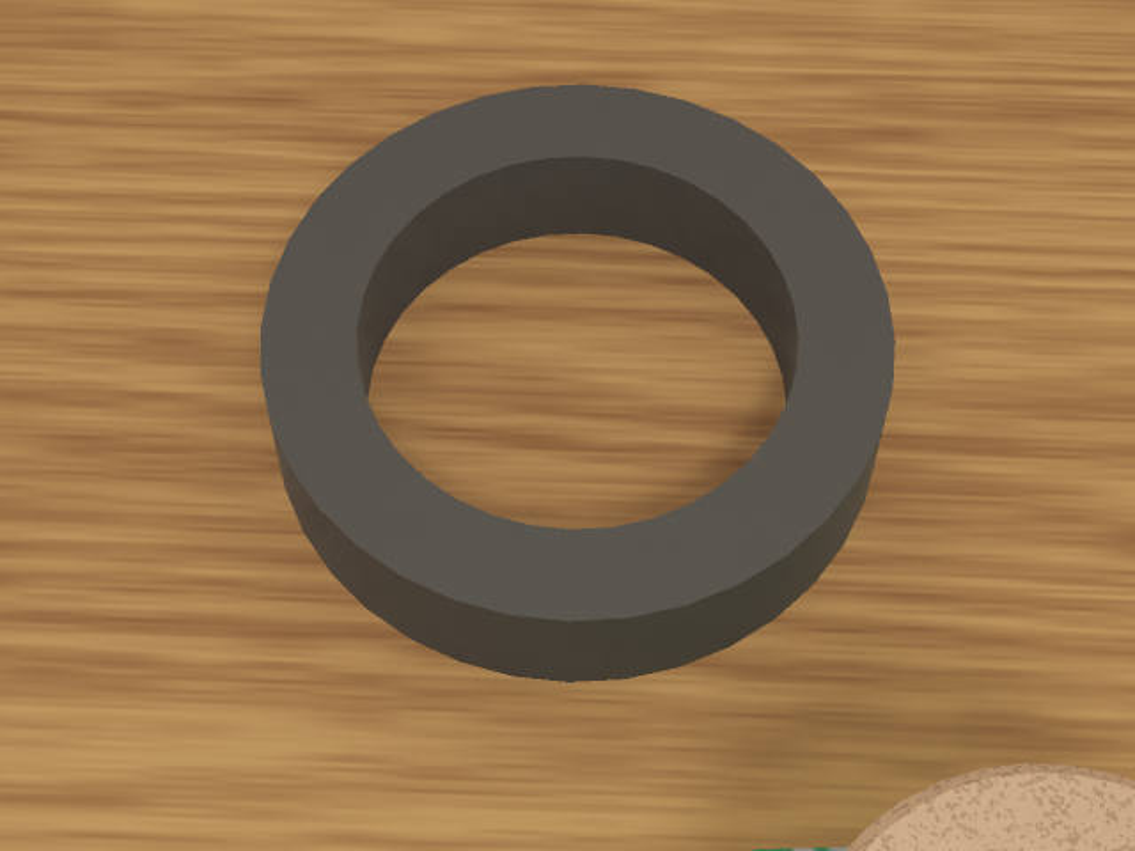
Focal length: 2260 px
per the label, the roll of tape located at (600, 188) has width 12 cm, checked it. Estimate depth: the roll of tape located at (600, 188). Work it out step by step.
True size ≈ 12.0 cm (given)
Endpoints: (263, 383), (892, 383)
Size in the image = 892 - 263 = 629 px
Depth = focal length · true size / size in the image = 2260 · 12.0 / 629 = 43.1 cm
